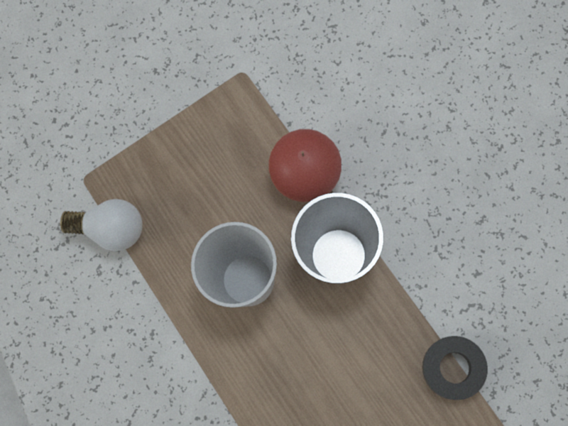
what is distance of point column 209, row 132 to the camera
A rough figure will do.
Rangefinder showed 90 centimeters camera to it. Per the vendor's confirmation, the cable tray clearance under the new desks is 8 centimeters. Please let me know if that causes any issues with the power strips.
90 centimeters
